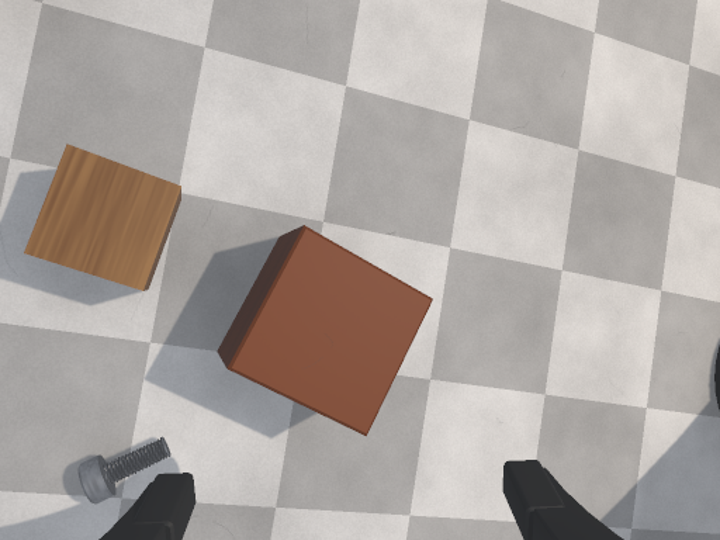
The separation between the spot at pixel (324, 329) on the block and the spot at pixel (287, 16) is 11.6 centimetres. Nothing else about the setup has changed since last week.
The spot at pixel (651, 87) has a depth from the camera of 25.6 centimetres.
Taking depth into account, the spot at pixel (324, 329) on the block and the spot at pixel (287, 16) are 11.6 centimetres apart.
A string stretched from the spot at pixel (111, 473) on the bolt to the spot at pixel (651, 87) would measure 25.6 centimetres.
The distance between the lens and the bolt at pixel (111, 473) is 18.2 centimetres.
